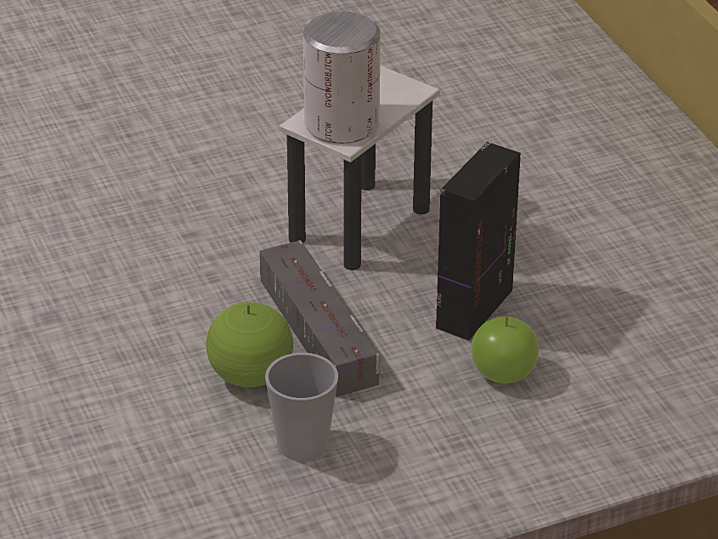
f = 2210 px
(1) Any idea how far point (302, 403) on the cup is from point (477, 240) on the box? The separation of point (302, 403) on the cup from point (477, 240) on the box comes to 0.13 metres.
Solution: 0.13 metres
